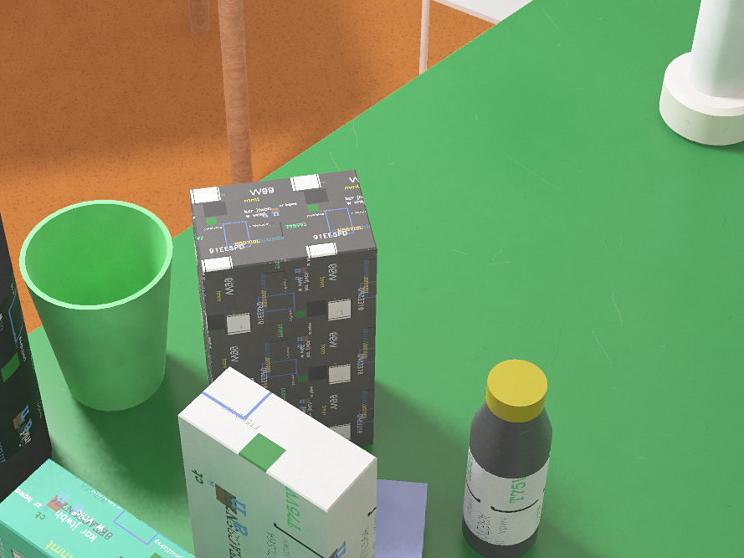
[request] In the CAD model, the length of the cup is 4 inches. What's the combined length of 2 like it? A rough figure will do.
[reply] 8 inches.
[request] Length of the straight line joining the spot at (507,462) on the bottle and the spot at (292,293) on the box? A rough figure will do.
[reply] 5 inches.
